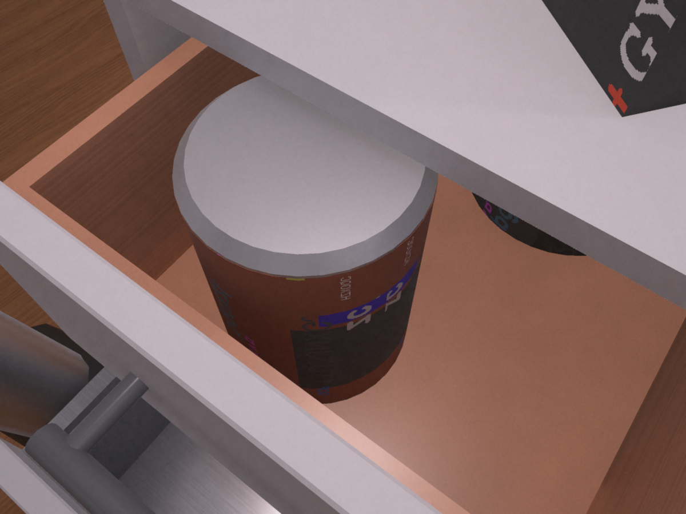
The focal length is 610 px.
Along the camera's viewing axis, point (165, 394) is 0.172 metres out.
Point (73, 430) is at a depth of 0.181 metres.
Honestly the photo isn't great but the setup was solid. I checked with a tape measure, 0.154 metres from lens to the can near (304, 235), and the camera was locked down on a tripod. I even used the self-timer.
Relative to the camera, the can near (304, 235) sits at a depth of 0.154 metres.
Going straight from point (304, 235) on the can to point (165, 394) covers 0.062 metres.
